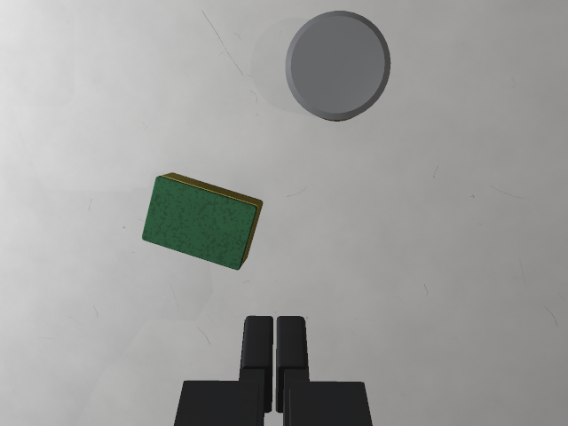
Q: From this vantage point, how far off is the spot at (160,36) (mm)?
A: 422
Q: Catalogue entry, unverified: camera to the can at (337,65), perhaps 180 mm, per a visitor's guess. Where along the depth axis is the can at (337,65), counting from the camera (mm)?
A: 293
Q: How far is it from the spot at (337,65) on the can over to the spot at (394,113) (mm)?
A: 134
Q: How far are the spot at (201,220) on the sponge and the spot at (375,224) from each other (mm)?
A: 156
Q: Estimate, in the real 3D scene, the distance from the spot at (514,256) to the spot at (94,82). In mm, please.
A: 413
